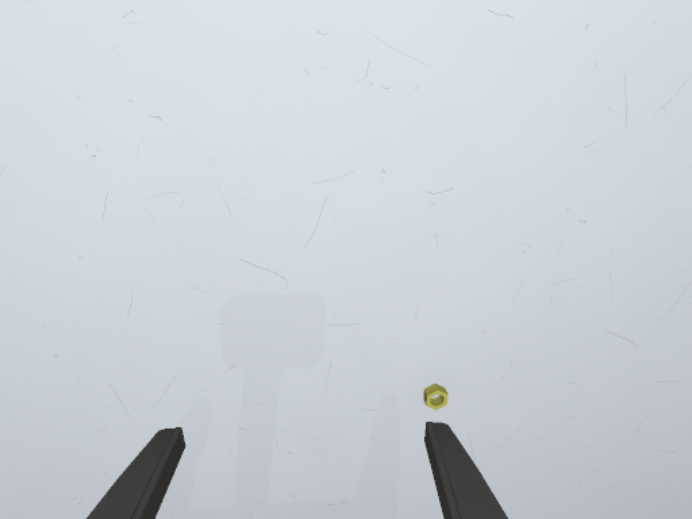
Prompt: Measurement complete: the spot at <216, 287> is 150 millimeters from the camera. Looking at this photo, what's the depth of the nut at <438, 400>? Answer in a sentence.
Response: The camera is 175 millimeters from the nut at <438, 400>.

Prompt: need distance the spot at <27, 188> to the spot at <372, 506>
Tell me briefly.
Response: 196 millimeters

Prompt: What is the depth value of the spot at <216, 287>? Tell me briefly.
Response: Depth: 150 millimeters.

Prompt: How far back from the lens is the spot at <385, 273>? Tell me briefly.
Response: Depth: 154 millimeters.

